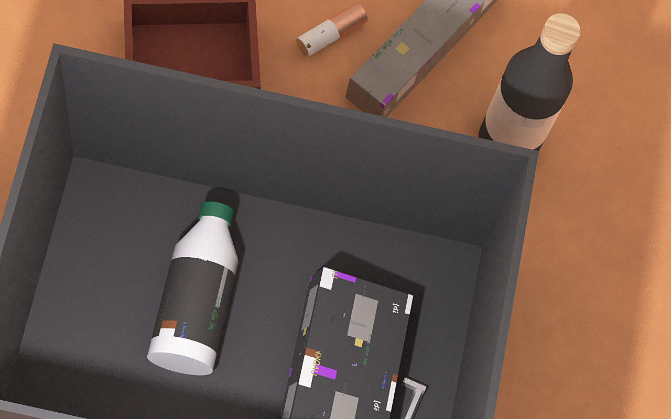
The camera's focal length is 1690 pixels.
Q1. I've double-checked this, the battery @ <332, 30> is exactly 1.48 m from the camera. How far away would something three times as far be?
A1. That would be 4.44 m.

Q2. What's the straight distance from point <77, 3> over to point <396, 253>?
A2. I get 0.36 m.

